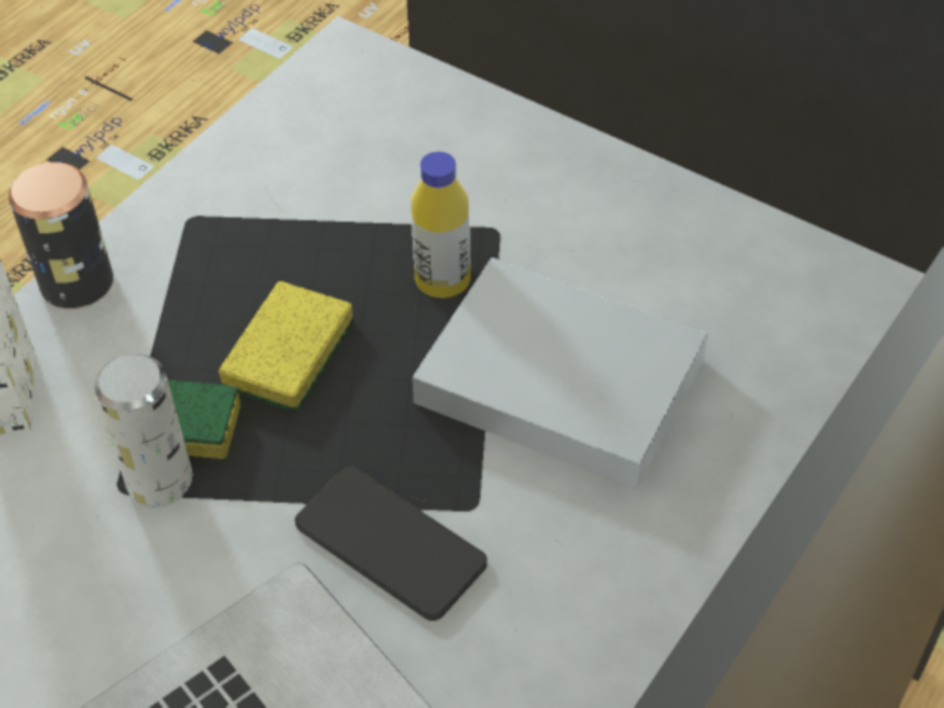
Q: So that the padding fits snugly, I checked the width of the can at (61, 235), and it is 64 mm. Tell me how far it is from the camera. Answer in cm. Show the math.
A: Physical size = 6.4 cm (given)
Endpoints: (25, 248), (98, 223)
Size in pixels = √((98 - 25)² + (248 - 223)²) = 77 px
Focal length ≈ 1530 px
Distance = focal length · physical size / size in pixels = 1530 · 6.4 / 77 = 127.2 cm
